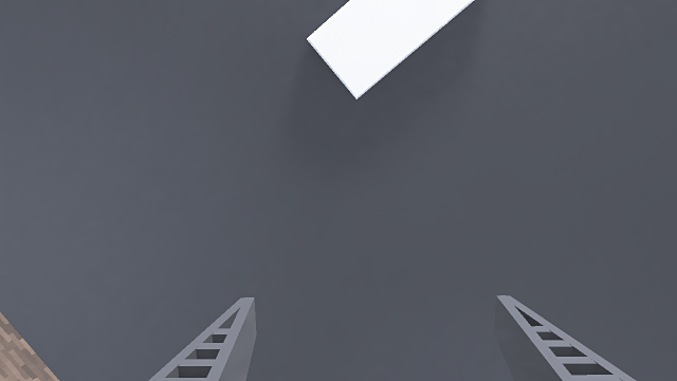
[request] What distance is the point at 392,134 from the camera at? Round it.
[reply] 16 in
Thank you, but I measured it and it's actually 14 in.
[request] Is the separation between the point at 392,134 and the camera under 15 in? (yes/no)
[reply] Yes
